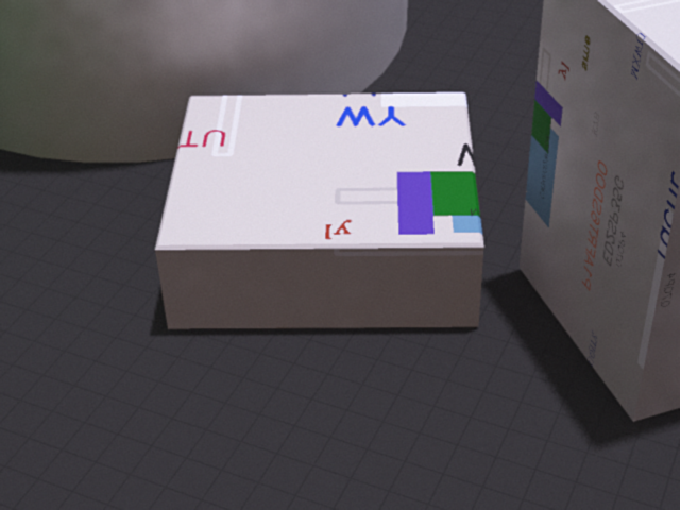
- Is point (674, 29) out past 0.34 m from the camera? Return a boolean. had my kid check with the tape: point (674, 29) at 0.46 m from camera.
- True.
